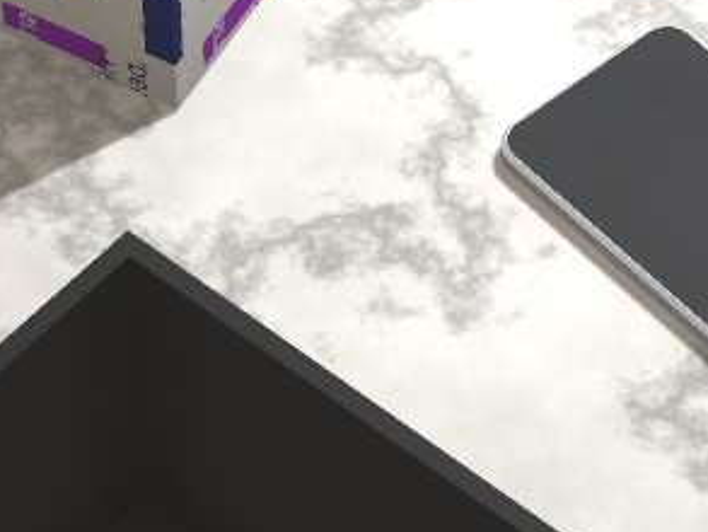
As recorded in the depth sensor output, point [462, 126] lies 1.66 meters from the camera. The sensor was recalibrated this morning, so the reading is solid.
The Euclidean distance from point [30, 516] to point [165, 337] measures 0.06 meters.
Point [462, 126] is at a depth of 1.66 meters.
